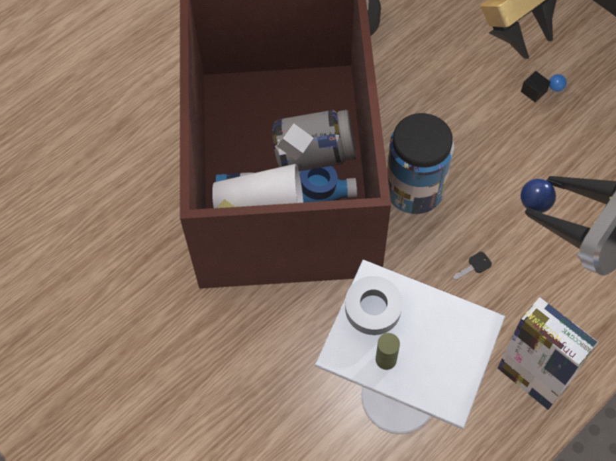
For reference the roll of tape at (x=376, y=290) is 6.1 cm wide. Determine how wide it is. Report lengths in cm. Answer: 6.1 cm
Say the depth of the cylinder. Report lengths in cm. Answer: 100.4 cm
